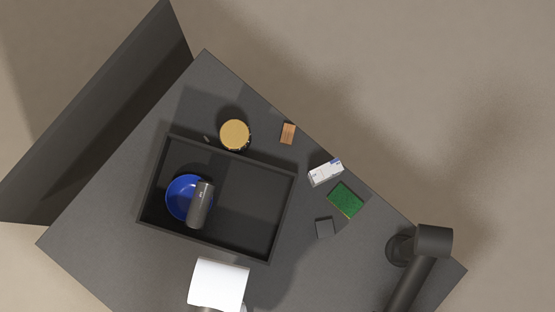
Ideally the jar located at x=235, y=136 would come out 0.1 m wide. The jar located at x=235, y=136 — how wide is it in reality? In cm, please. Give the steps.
Distance from the camera ~ 290.1 cm
Edges: (218, 136), (251, 136)
Apparent span = 251 - 218 = 33 px
Focal length ~ 1080 px
Real span = distance from the camera * apparent span / focal length = 290.1 * 33 / 1080 = 8.9 cm
